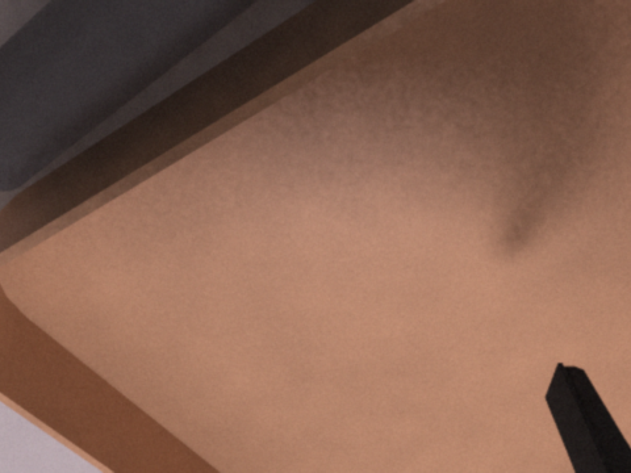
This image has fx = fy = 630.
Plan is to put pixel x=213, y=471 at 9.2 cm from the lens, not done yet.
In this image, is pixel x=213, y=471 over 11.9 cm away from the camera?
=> Yes
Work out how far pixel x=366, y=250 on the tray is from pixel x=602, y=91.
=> 4.9 cm
